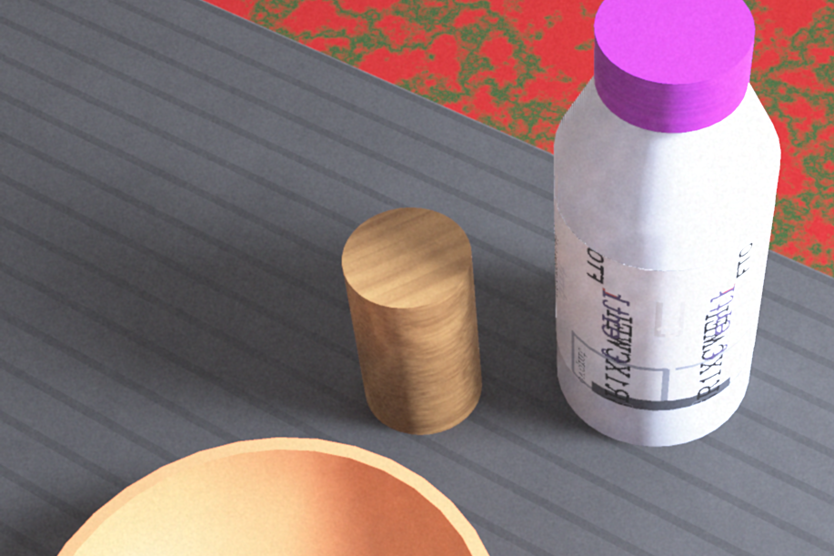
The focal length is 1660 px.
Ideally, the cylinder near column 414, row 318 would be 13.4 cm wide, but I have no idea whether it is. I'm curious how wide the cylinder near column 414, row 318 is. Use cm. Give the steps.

Depth: about 36.3 cm
Edge pixels: (353, 328), (475, 313)
Size in the image = sqrt((475 - 353)^2 + (328 - 313)^2) = 123 px
Physical size = depth * size in the image / focal length = 36.3 * 123 / 1660 = 2.7 cm
